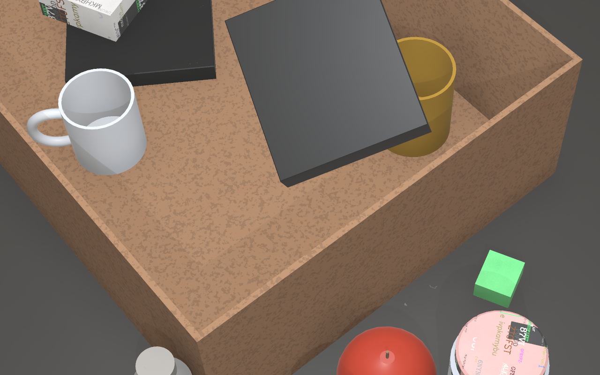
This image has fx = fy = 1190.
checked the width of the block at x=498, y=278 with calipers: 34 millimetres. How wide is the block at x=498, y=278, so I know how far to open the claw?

34 millimetres

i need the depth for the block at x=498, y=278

about 1042 millimetres

